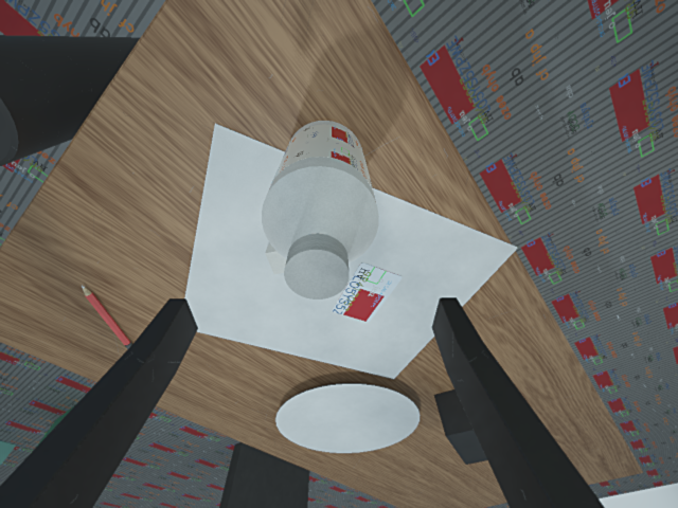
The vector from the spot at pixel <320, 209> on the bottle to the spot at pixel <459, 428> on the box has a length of 457mm.
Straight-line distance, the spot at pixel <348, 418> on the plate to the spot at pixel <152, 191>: 483mm.
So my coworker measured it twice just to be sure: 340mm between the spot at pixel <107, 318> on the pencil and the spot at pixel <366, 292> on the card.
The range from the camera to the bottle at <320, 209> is 153mm.
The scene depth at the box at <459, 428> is 467mm.
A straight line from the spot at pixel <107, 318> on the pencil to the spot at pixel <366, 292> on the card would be 340mm long.
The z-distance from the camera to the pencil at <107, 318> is 387mm.
